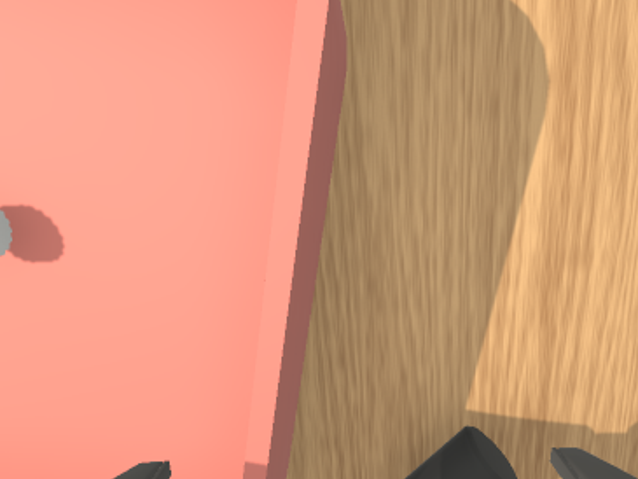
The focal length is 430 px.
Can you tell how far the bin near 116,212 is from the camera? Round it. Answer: 16 centimetres
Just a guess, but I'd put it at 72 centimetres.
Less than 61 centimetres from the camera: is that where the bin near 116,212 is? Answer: Yes
